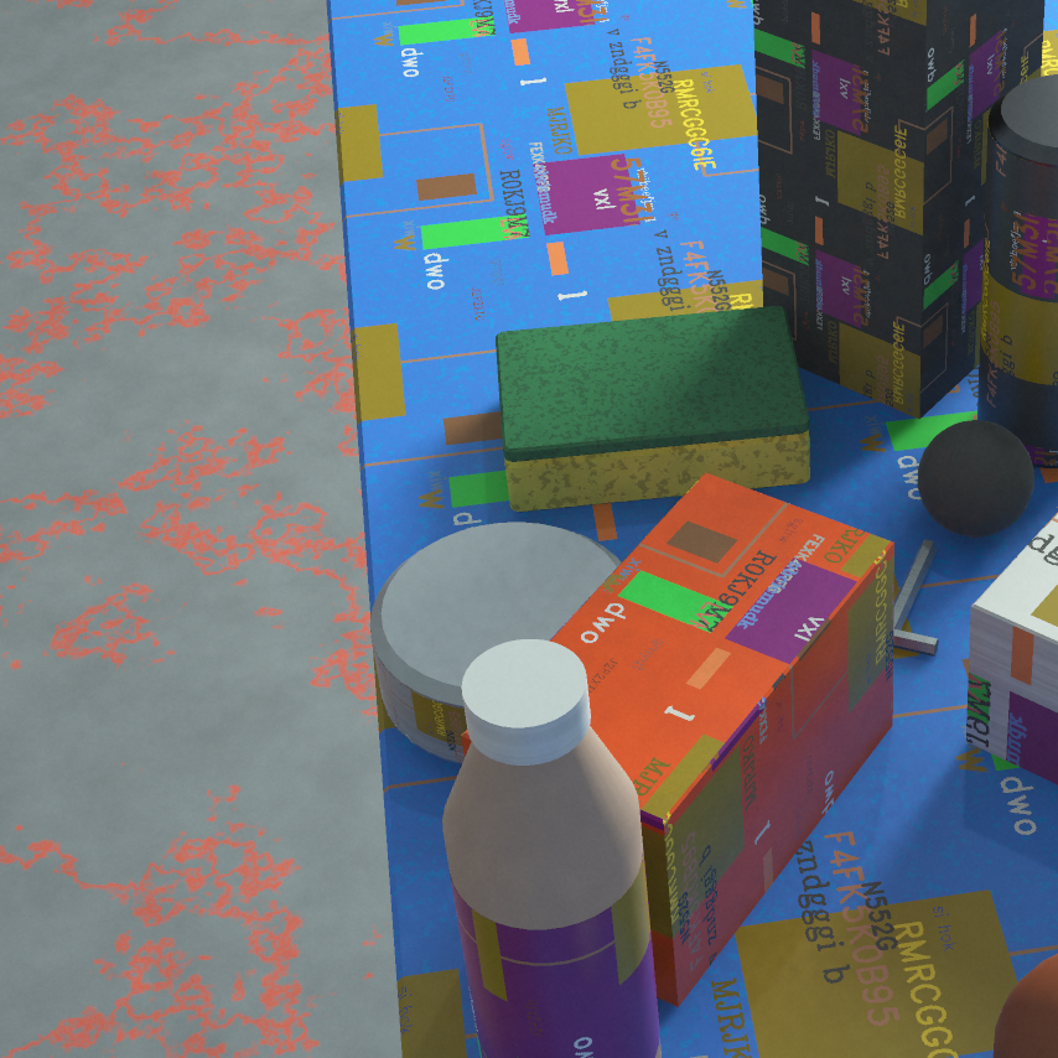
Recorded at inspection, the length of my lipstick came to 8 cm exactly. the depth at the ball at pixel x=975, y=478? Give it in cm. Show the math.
Real size ~ 3.9 cm
Endpoints: (918, 478), (1033, 478)
Size in pixels = 1033 - 918 = 115 px
Focal length ~ 2540 px
Distance from the camera = focal length * real size / size in pixels = 2540 * 3.9 / 115 = 86.1 cm
